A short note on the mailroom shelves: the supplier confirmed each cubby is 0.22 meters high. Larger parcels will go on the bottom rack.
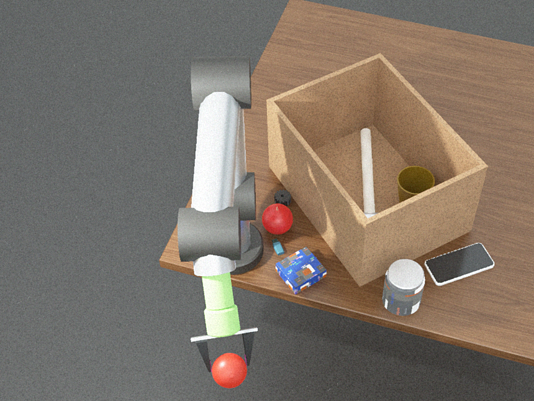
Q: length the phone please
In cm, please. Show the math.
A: Distance ≈ 192.7 cm
Edges: (429, 274), (488, 253)
Size in the image = sqrt((488 - 429)^2 + (274 - 253)^2) = 63 px
Focal length ≈ 880 px
True size = distance * size in the image / focal length = 192.7 * 63 / 880 = 13.8 cm
